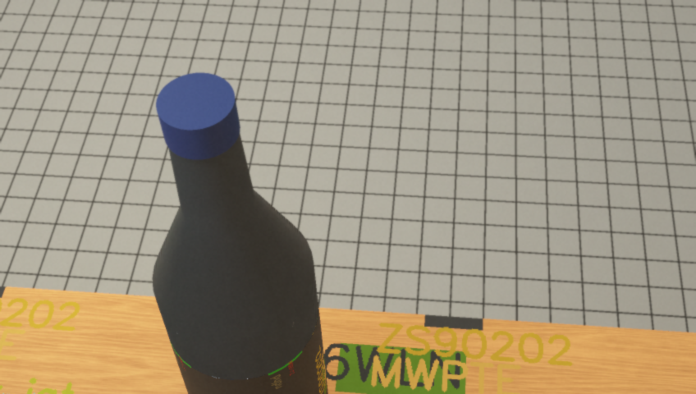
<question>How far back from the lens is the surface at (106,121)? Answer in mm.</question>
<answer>1779 millimetres</answer>
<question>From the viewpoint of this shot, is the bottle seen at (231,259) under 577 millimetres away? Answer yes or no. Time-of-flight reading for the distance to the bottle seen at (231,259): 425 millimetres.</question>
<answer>yes</answer>
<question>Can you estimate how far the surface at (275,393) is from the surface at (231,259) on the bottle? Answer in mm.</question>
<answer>98 millimetres</answer>
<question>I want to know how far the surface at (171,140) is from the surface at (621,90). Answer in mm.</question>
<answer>1519 millimetres</answer>
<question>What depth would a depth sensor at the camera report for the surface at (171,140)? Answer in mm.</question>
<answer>378 millimetres</answer>
